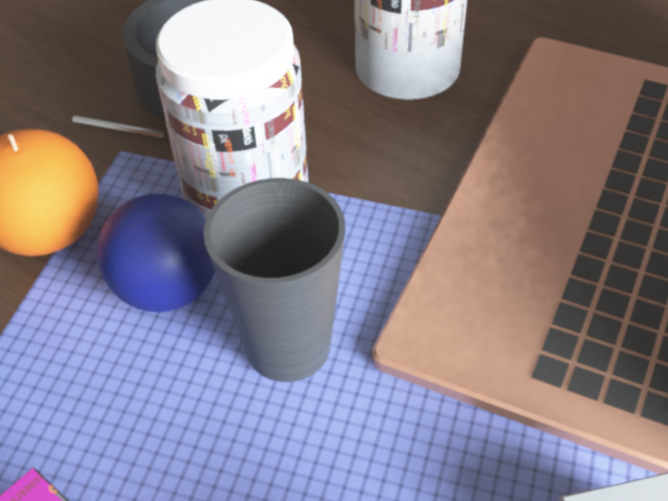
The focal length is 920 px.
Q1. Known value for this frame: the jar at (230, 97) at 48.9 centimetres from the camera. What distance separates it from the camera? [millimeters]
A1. 489 mm

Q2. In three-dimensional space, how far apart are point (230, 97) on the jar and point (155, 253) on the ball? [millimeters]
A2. 91 mm

